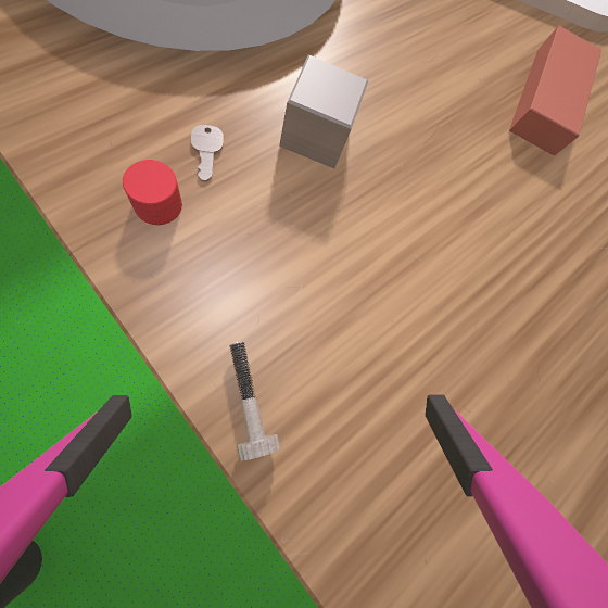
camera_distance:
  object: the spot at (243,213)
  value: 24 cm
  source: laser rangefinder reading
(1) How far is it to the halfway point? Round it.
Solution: That comes to 12 cm.
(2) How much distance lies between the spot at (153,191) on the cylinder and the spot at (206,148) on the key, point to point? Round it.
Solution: The 3D distance between the spot at (153,191) on the cylinder and the spot at (206,148) on the key comes to 6 cm.
